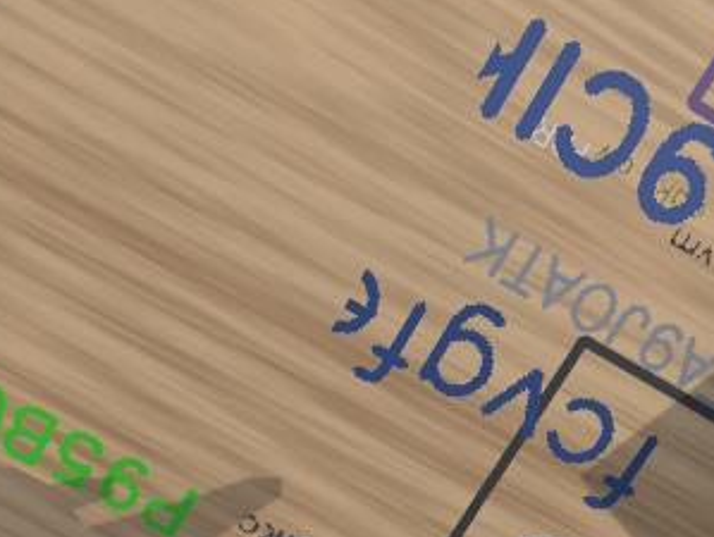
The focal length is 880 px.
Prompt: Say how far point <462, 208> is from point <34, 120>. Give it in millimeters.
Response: About 109 millimeters

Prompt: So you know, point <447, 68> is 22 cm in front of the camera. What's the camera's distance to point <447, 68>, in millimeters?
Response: 220 millimeters

